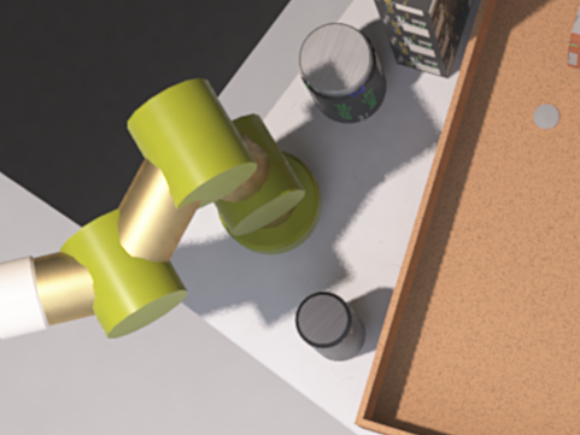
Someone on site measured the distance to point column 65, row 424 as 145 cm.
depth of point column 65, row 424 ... 145 cm
